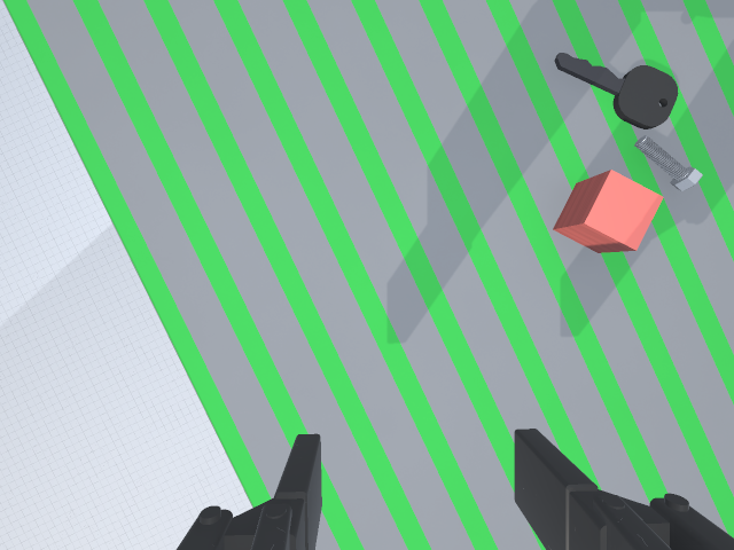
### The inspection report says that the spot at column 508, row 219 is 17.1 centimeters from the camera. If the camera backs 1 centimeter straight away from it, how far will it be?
18.1 centimeters.

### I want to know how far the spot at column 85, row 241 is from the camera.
Around 95.8 centimeters.

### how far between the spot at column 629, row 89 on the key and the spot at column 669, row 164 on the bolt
Around 3.8 centimeters.

